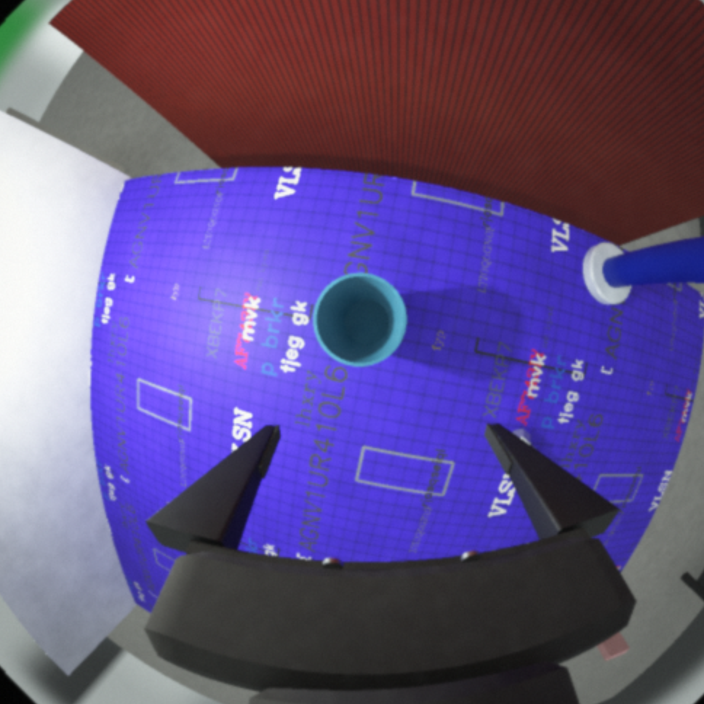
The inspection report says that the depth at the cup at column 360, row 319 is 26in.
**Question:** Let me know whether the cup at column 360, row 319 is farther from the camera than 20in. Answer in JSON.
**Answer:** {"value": true}

